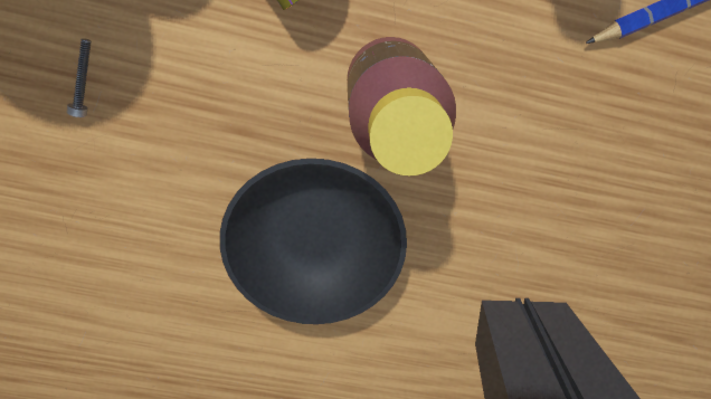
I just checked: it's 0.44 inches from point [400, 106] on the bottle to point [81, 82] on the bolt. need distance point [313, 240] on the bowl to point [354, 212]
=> I'd say 1.2 inches.
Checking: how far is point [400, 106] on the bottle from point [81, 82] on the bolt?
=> I think there's been a mix-up: it looks like 7 inches, not 0.44 inches.
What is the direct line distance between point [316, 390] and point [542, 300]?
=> The distance is about 6.1 inches.
